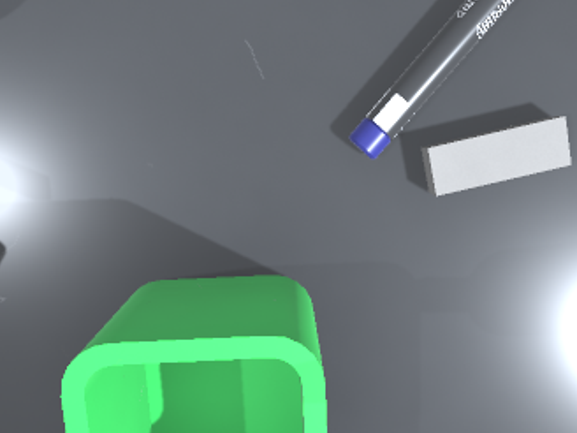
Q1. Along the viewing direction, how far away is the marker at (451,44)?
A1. 22.9 cm.

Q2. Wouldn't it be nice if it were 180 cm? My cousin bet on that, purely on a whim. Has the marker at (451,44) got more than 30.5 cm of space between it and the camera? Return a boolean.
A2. False

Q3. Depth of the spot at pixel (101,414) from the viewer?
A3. 19.3 cm.

